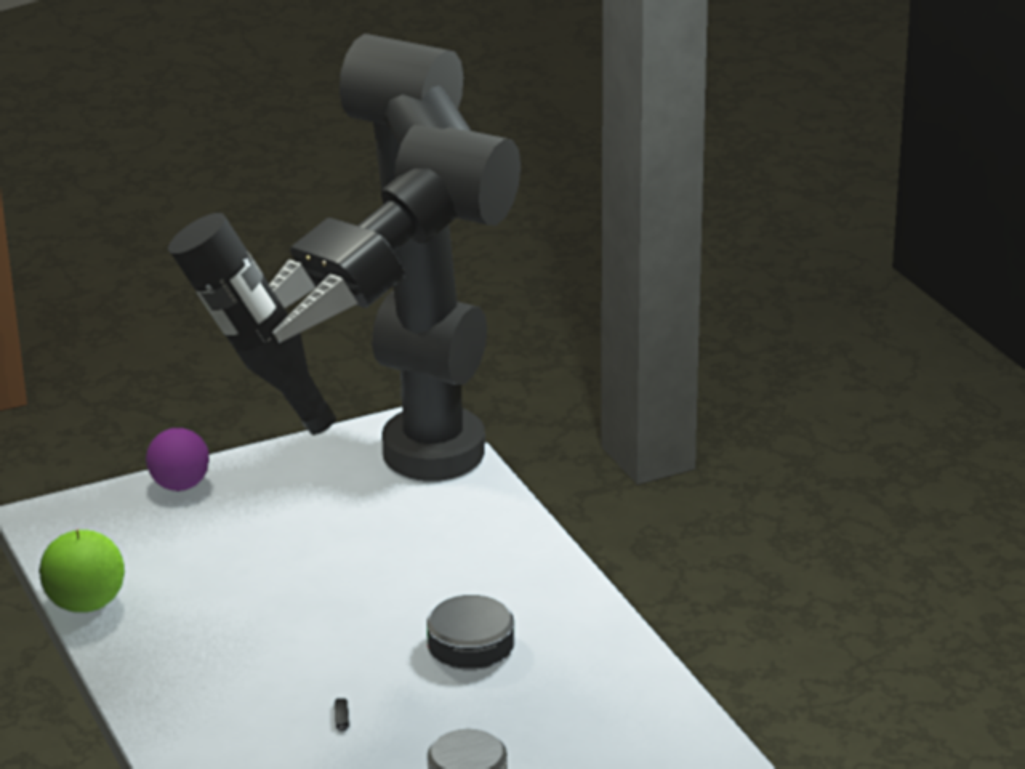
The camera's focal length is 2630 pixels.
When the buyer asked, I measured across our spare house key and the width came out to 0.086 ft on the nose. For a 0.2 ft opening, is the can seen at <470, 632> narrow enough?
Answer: No
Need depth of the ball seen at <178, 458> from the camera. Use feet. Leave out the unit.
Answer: 9
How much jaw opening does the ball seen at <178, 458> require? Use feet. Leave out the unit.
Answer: 0.2
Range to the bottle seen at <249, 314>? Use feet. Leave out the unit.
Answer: 7.9
